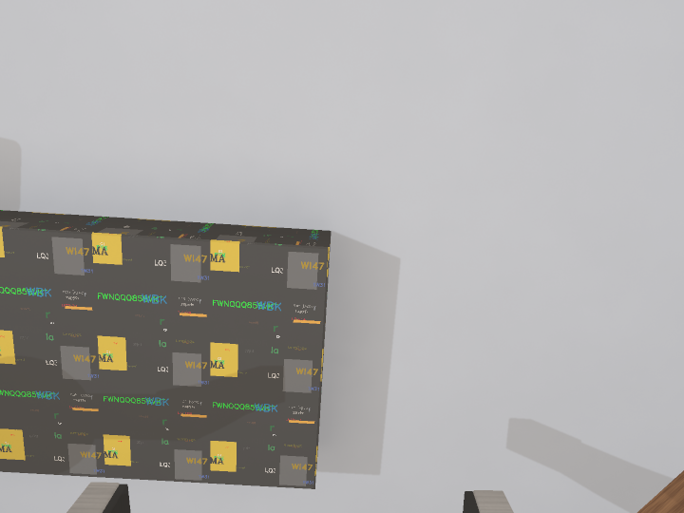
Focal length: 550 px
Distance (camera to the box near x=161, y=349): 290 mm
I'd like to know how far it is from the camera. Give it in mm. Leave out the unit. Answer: 290
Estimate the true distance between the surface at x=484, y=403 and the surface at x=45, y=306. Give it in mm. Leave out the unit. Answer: 256
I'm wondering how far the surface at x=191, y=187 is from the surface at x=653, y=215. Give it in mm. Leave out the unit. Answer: 258
